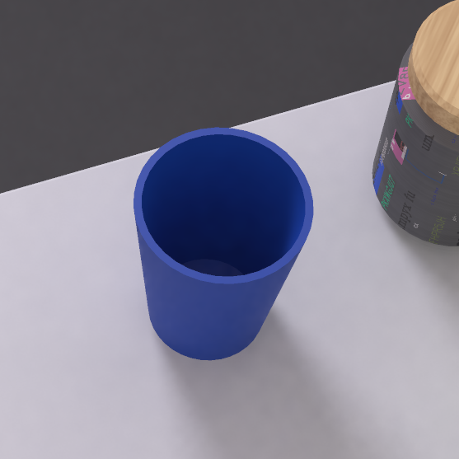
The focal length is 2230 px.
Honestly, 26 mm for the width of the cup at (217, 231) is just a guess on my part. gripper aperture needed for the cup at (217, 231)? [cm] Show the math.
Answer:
Depth: about 81.4 cm
Opposite edges: (133, 200), (285, 278)
Size in pixels = sqrt((285 - 133)^2 + (278 - 200)^2) = 171 px
Actual size = depth * size in pixels / focal length = 81.4 * 171 / 2230 = 6.2 cm
